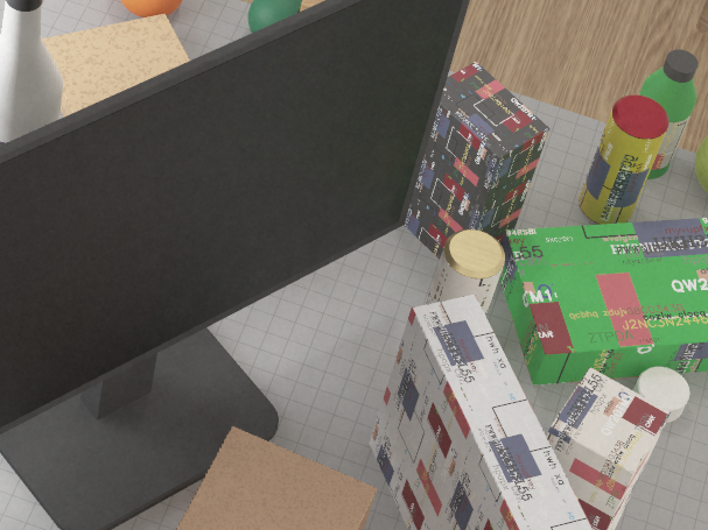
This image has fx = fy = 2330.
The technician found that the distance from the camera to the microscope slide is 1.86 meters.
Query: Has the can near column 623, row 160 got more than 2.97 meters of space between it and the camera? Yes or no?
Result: No.
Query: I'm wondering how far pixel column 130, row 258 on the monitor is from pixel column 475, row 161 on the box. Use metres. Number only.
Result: 0.38
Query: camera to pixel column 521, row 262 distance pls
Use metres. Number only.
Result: 2.08
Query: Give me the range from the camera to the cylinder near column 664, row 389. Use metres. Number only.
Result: 2.06
